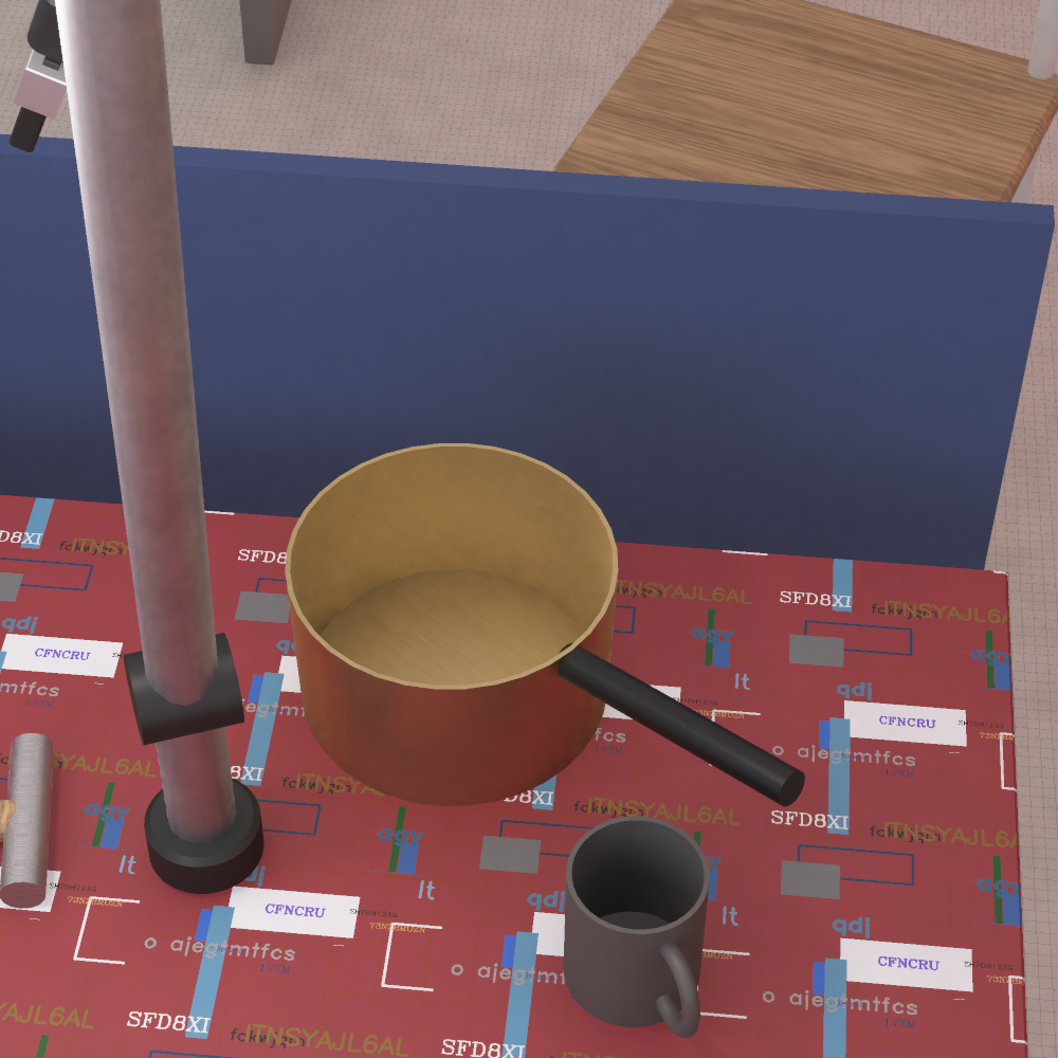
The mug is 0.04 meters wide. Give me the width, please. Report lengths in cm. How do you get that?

True span: about 4.0 cm (from the question)
Answer: 4.0 cm
